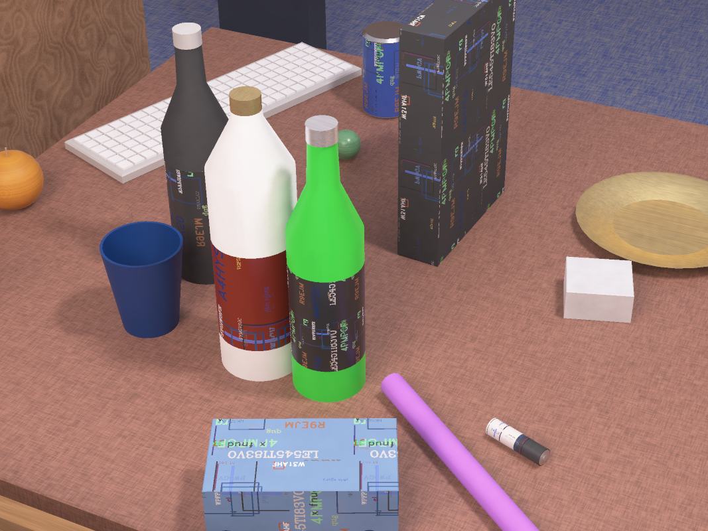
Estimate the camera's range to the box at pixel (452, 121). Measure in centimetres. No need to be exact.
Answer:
Its depth is about 142 cm.
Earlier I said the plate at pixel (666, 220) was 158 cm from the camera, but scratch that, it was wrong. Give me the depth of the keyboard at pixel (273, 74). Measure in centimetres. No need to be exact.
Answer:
Around 188 cm.
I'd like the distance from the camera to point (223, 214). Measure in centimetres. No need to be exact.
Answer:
I'd estimate 123 cm.
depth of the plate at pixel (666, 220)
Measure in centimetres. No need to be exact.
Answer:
157 cm, roughly.
